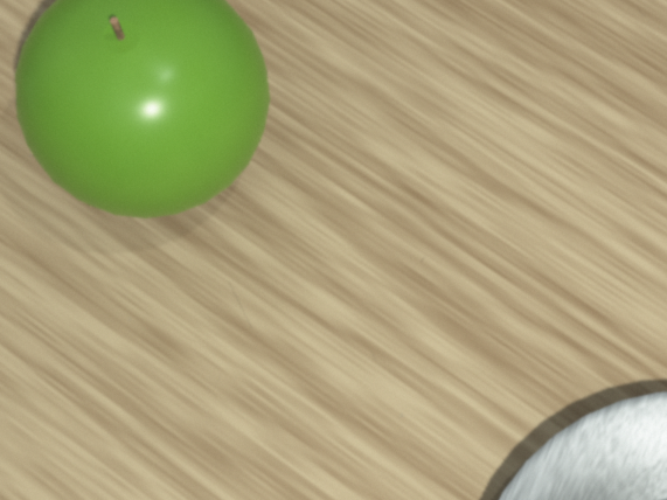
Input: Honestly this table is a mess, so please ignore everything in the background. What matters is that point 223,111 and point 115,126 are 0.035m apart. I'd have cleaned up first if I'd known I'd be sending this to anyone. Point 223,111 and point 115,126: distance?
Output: The vector from point 223,111 to point 115,126 has a length of 0.035m.
